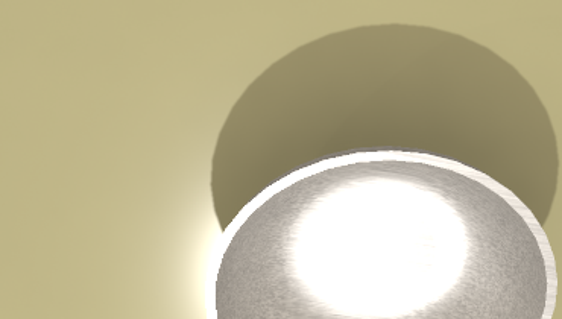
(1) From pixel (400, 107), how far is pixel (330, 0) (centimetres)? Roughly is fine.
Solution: 4
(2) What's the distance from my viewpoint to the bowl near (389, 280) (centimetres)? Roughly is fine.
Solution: 29
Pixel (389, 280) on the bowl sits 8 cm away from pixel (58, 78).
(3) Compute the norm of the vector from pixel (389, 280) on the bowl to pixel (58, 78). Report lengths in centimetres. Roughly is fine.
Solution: 8
